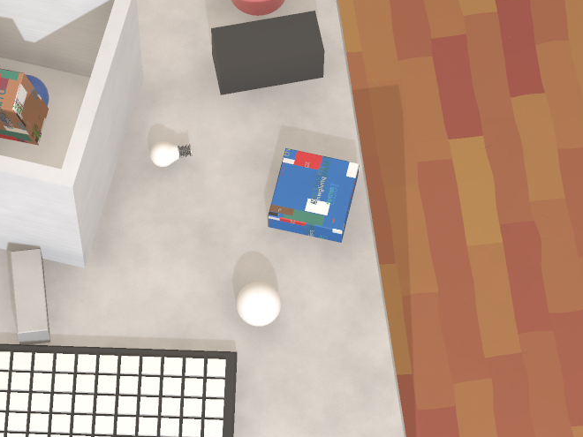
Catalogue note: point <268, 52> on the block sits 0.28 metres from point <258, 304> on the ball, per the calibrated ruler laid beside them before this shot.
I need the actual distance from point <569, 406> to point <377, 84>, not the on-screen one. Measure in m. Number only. 0.53
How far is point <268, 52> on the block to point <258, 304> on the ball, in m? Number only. 0.28
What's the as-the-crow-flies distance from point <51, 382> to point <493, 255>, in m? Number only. 1.06
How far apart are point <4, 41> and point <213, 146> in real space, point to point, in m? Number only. 0.25
